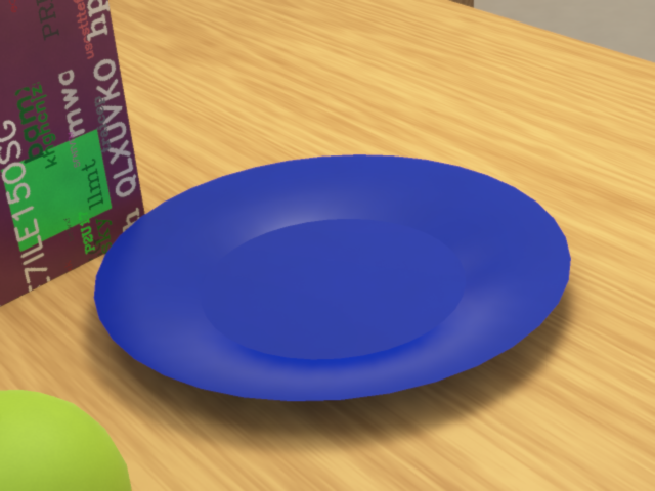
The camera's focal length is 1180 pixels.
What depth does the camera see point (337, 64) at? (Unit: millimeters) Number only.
721

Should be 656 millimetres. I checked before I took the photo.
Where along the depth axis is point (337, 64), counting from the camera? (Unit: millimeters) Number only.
656

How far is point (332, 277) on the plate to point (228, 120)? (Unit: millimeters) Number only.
174

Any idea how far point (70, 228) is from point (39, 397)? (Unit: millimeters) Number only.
171

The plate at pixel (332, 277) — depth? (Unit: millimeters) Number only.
452

